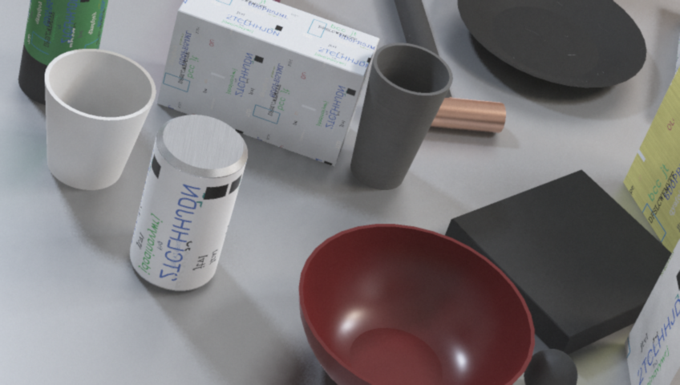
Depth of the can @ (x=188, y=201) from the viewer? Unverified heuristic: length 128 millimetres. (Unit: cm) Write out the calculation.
Actual size ≈ 13.2 cm
Opposite edges: (162, 287), (210, 117)
Apparent size = √((210 - 162)² + (287 - 117)²) = 177 px
Focal length ≈ 1660 px
Depth = focal length × actual size / apparent size = 1660 × 13.2 / 177 = 123.8 cm
